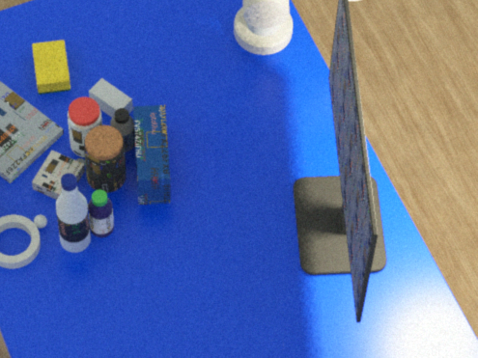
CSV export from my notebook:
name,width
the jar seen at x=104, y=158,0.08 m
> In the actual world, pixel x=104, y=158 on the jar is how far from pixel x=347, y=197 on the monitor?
~0.49 m
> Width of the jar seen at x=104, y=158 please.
0.08 m
